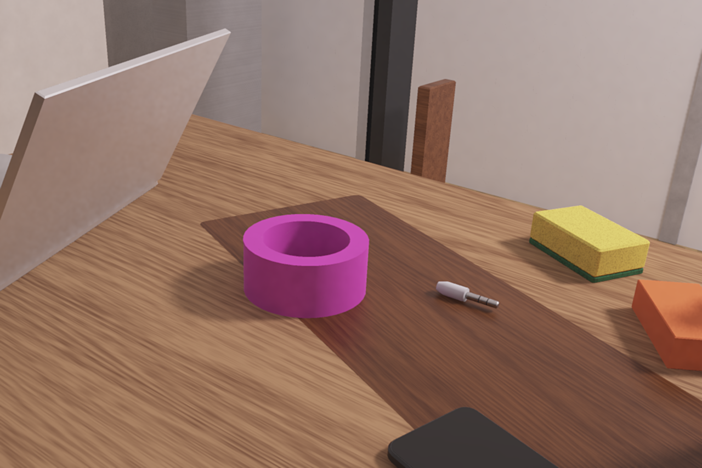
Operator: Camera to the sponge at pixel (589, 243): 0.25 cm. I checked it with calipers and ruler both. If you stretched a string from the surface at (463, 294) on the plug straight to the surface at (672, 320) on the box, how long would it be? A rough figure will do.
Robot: Approximately 17 cm.
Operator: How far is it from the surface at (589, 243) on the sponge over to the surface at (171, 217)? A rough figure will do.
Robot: Approximately 43 cm.
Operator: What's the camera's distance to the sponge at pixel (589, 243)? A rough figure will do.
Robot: About 69 cm, going by the photo. Is 0.25 cm a typo?
